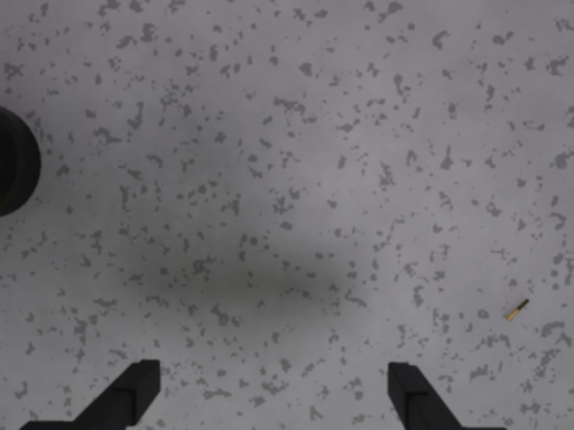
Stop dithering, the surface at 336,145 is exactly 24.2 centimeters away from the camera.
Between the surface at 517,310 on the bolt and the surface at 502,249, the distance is 4.3 centimeters.
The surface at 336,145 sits 24.2 centimeters from the camera.
